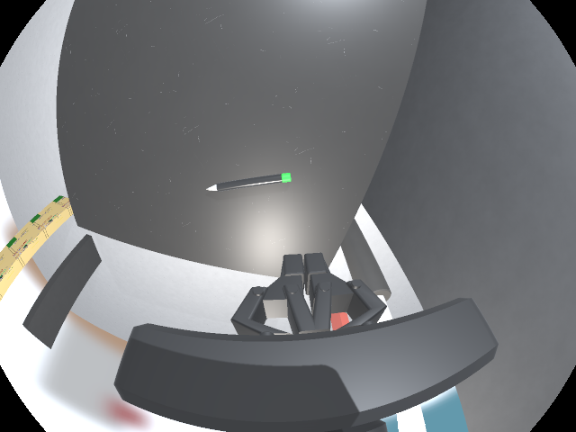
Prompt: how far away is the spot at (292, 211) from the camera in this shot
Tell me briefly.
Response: Close to 34 centimetres.

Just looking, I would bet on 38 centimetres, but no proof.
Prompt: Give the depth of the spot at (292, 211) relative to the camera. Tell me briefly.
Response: Looks like 34 centimetres.

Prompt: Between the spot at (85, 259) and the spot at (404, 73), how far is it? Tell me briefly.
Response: 233 centimetres or so.

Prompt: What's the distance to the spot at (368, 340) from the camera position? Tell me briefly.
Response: Depth: 5 centimetres.

